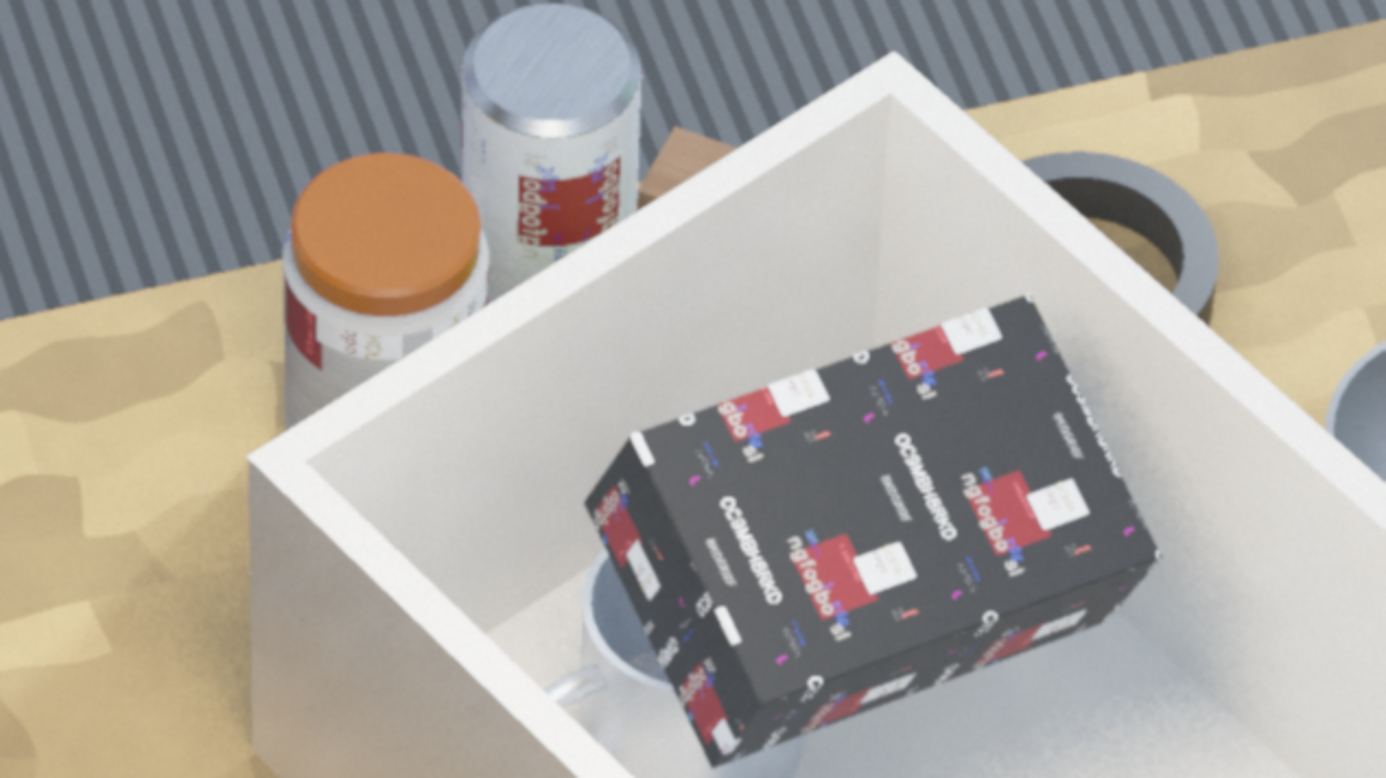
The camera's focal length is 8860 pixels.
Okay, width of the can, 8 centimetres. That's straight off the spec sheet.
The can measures 8 centimetres across.
